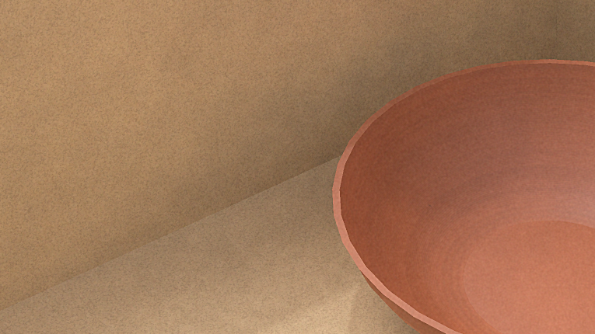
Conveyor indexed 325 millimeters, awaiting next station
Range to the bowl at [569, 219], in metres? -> 0.648 m
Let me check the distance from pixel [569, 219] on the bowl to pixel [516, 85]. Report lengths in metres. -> 0.065 m
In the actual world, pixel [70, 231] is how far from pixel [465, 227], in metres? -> 0.172 m
